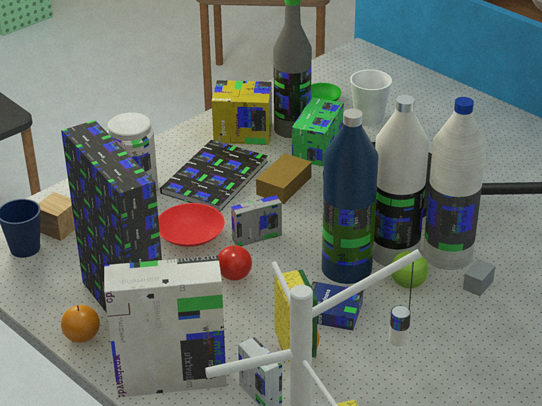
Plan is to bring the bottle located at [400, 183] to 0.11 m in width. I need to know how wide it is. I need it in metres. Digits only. 0.08
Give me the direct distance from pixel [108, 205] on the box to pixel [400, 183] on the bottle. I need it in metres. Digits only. 0.48
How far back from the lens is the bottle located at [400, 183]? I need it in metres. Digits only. 1.8
